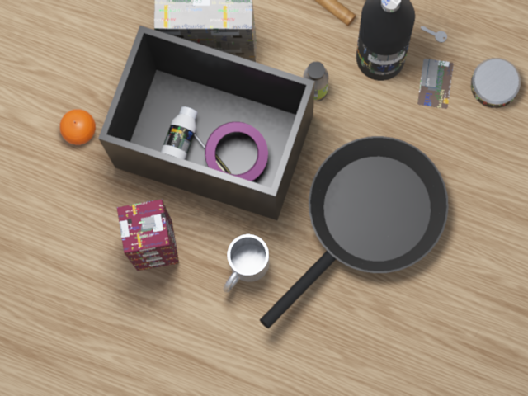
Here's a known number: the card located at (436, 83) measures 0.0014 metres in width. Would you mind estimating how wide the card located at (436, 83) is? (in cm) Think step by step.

0.0014 metres can't be right, so I'll go by the picture.
Distance from the camera ≈ 260.9 cm
Opposite edges: (421, 81), (449, 85)
Size in pixels = sqrt((449 - 421)^2 + (85 - 81)^2) = 28 px
Focal length ≈ 1470 px
Real size = distance from the camera * size in pixels / focal length = 260.9 * 28 / 1470 = 5.0 cm
